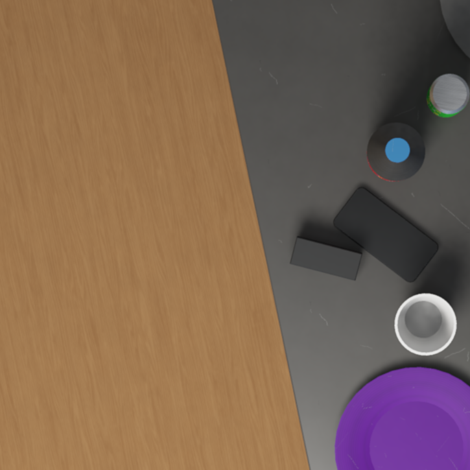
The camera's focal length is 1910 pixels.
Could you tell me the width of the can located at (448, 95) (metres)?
About 0.06 metres
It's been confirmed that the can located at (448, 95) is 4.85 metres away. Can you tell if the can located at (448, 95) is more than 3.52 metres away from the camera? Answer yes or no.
Yes
